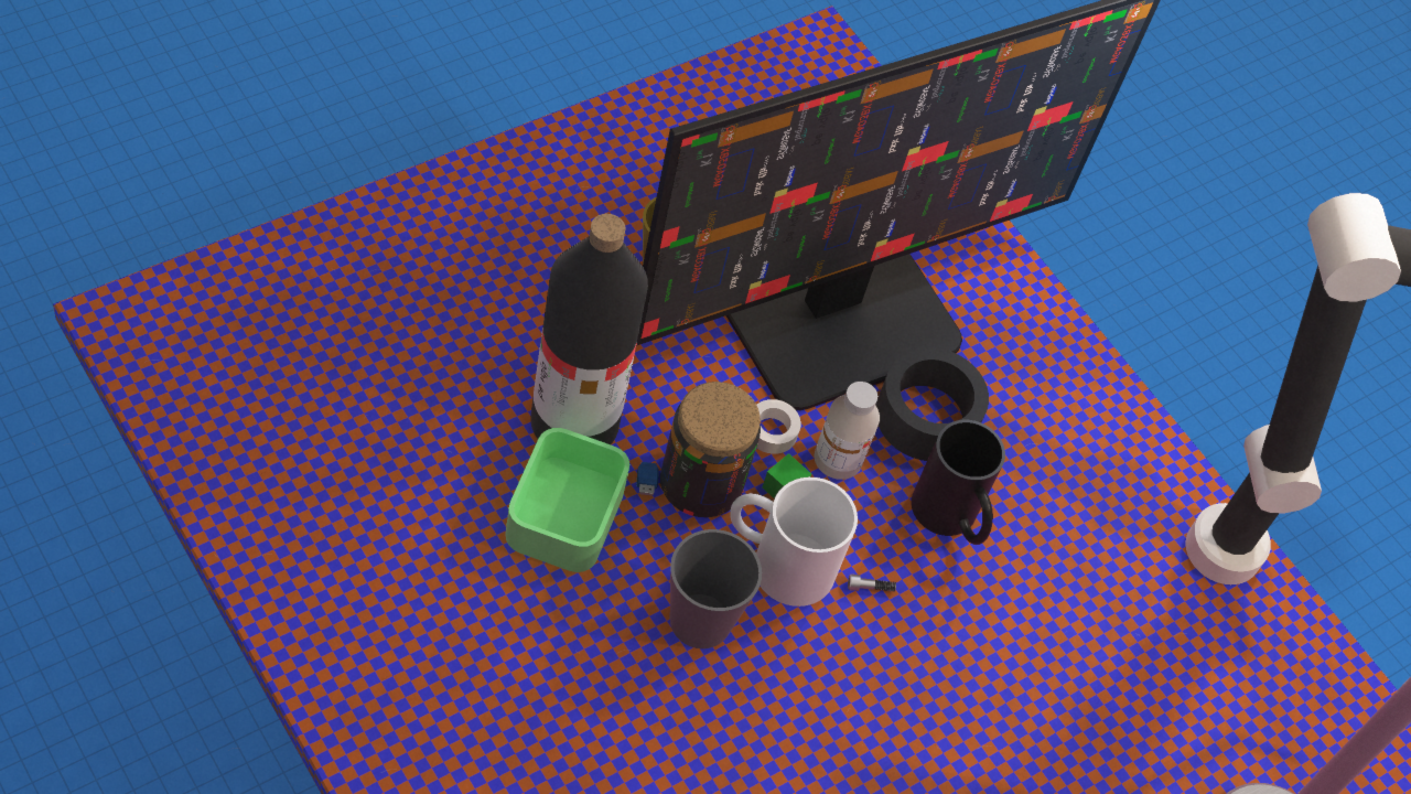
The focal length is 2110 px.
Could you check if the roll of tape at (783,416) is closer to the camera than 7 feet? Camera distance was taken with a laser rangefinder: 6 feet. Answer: Yes.
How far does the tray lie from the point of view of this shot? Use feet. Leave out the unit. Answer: 6
